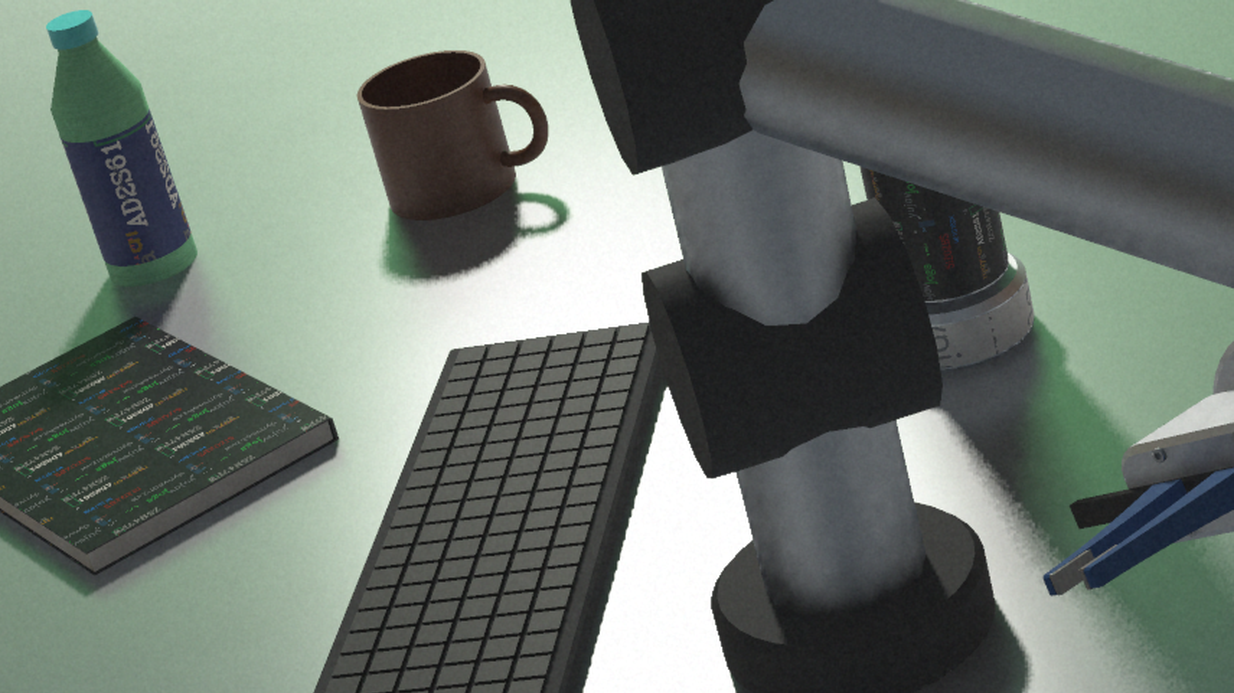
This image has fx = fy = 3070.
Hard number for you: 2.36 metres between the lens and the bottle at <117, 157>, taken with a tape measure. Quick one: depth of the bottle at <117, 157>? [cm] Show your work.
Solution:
Depth ≈ 236.0 cm (as stated)
No estimate is needed, so the answer is 236.0 cm.
